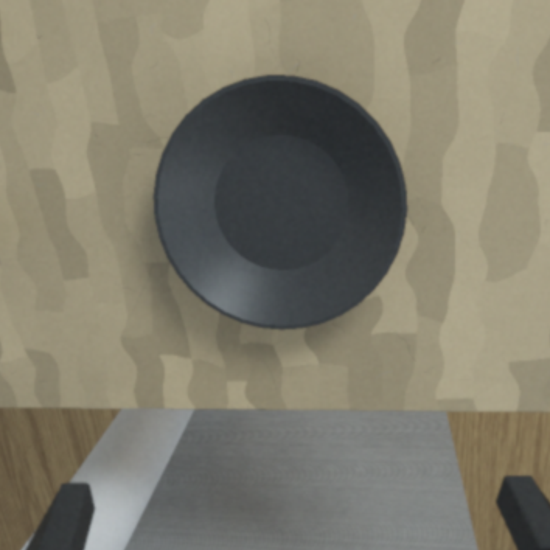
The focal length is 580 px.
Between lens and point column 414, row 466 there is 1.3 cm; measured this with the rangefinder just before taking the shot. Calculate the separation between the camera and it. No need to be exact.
I think there's been a mix-up: it looks like 89 cm, not 1.3 cm.
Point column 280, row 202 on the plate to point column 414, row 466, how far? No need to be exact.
67 cm
